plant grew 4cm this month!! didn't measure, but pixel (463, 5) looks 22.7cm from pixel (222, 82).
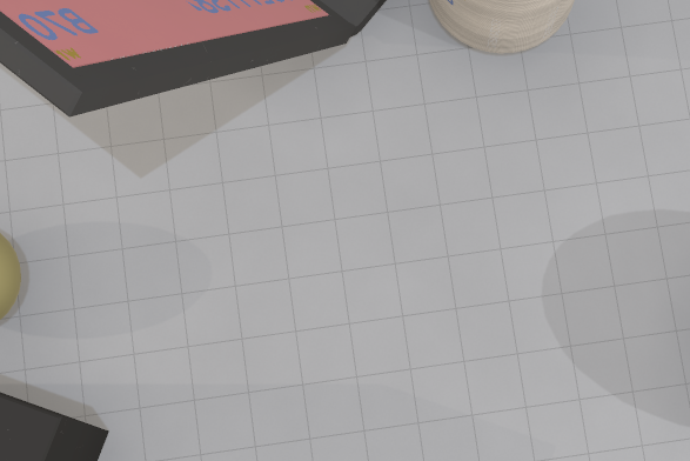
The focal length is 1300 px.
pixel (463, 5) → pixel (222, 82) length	10.4cm
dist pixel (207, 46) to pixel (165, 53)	2.6cm
